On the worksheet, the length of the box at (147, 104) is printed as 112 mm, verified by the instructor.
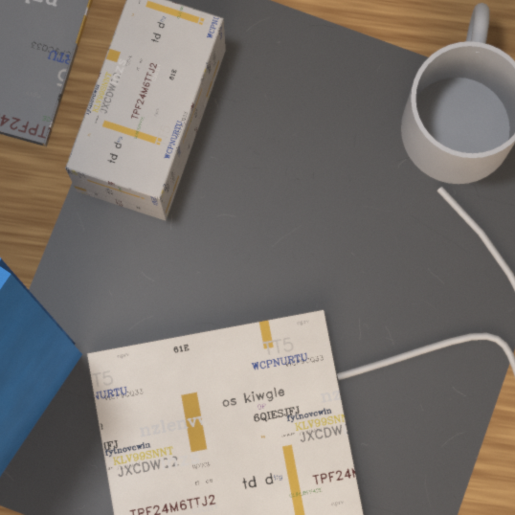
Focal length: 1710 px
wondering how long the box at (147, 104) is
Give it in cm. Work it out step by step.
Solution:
Real size = 11.2 cm (from the question)
There's nothing to calculate: the length is 11.2 cm.
